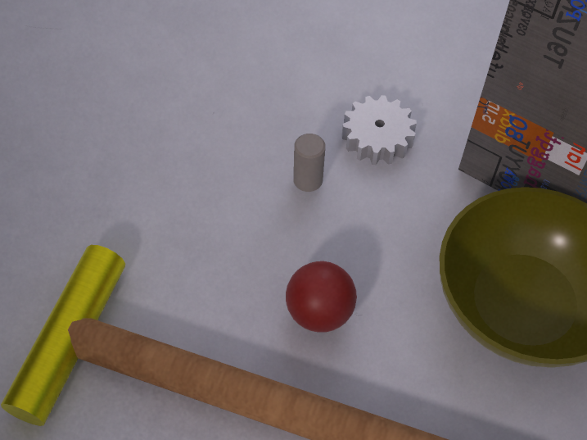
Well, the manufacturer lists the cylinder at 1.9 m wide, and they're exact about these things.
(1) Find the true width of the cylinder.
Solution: I think there's been a mix-up: it looks like 1.9 centimeters, not 1.9 m.
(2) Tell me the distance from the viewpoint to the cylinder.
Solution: roughly 55.6 centimeters
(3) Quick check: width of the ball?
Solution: roughly 4.1 centimeters
